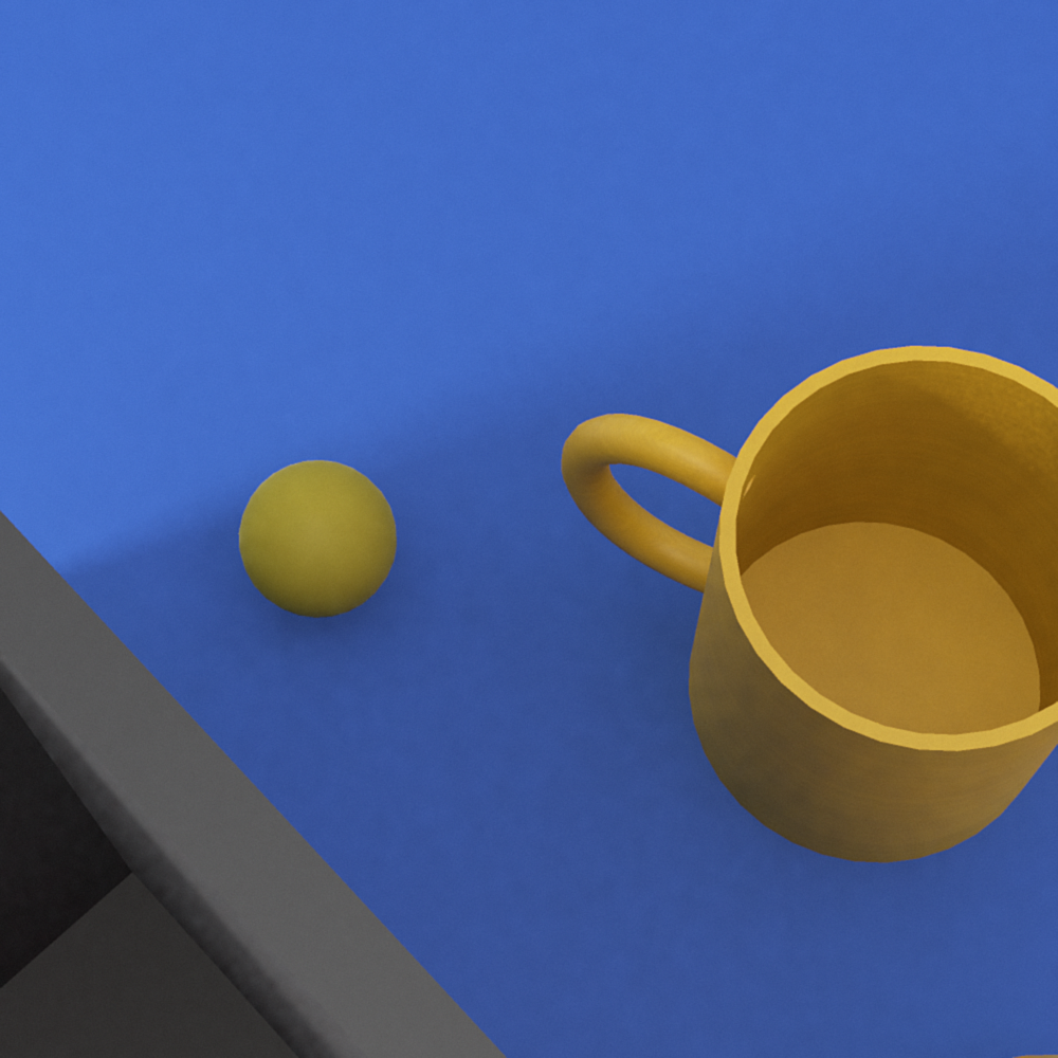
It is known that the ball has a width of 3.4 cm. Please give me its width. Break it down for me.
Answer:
Real span = 3.4 cm (your figure)
There's nothing to calculate: the width is 3.4 cm.
